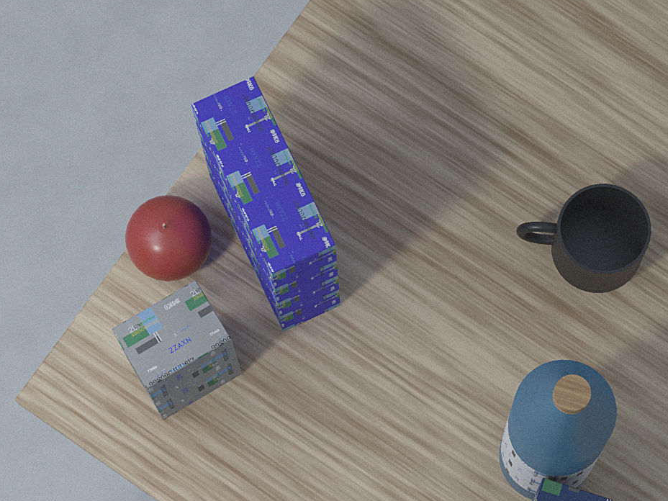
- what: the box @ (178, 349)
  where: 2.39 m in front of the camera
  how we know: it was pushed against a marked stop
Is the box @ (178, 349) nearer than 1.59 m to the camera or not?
no
